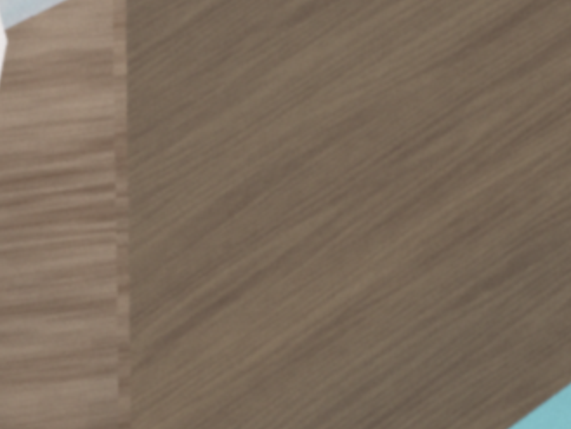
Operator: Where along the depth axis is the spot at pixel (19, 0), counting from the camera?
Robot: The spot at pixel (19, 0) sits about 1.31 m away.
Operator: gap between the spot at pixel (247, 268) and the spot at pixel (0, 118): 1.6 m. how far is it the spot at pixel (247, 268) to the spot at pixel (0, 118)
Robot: It comes to 1.6 m.
